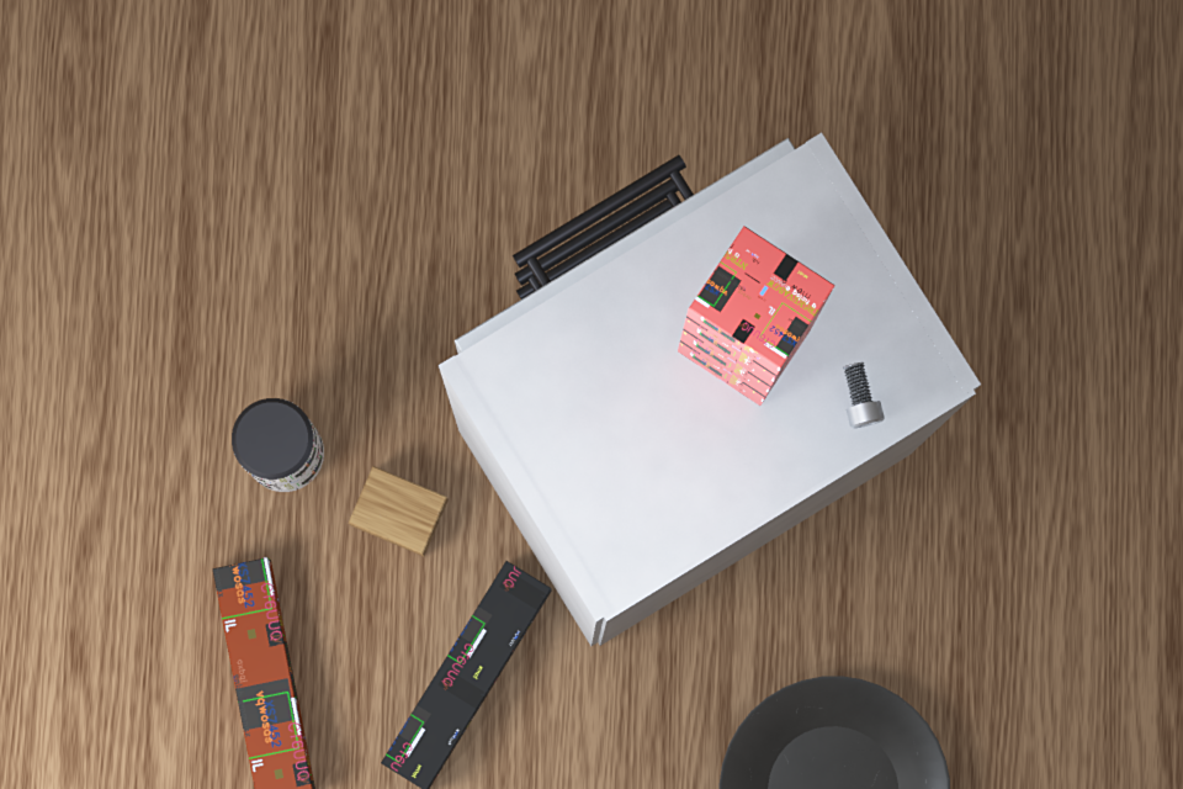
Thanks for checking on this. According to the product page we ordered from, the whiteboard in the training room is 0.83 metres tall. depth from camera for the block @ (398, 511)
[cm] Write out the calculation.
Actual span ≈ 6.9 cm
Opposite edges: (360, 495), (437, 527)
Span in the image = √((437 - 360)² + (527 - 495)²) = 83 px
Focal length ≈ 3230 px
Distance = focal length · actual span / span in the image = 3230 · 6.9 / 83 = 268.5 cm
